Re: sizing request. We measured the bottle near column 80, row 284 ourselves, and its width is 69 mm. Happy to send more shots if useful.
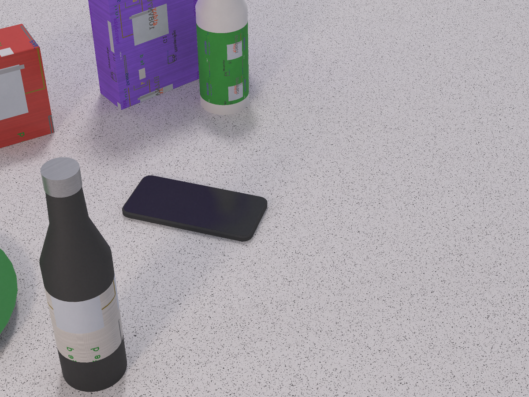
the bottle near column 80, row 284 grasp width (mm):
69
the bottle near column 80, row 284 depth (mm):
893
